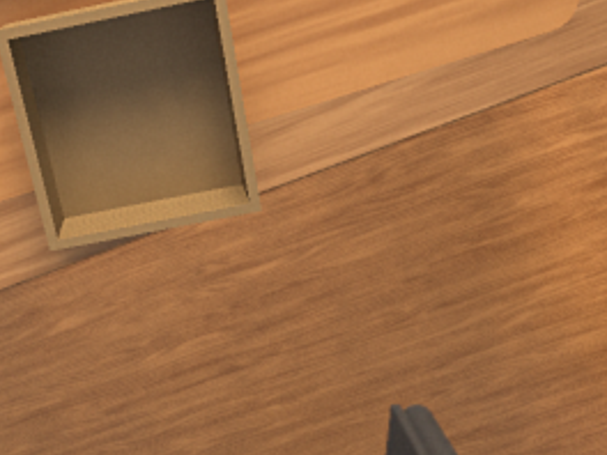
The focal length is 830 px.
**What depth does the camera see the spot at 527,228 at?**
1.464 m

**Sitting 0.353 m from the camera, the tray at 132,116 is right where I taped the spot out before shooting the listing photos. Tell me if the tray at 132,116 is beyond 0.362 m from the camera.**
no

